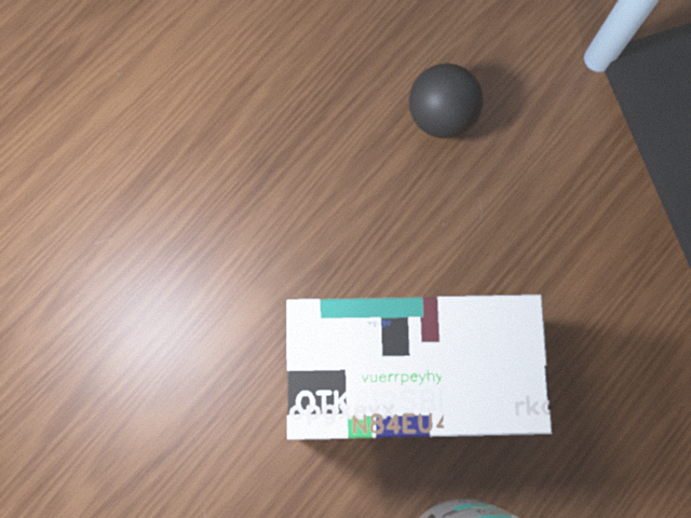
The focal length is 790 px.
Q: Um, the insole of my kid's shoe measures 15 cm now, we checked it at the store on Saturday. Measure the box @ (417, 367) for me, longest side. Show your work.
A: Distance ≈ 37.3 cm
Opposite edges: (287, 369), (545, 364)
Apparent size = sqrt((545 - 287)^2 + (369 - 364)^2) = 258 px
Physical size = distance * apparent size / focal length = 37.3 * 258 / 790 = 12.2 cm
